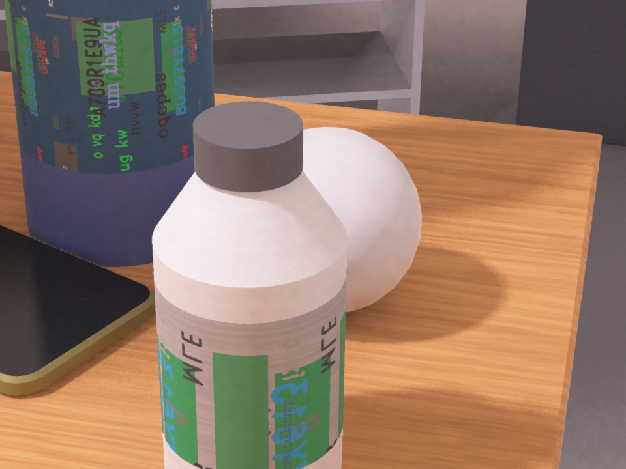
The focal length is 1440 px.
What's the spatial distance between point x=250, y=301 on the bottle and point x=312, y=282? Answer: 1.8cm or so.
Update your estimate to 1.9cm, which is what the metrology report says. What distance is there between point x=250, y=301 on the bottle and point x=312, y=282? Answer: 1.9cm, going by the figure you gave.
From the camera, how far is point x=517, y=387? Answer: 51.4cm from the camera.
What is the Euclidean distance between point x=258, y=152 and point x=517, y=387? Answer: I get 16.1cm.
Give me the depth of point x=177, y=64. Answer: Depth: 55.3cm.
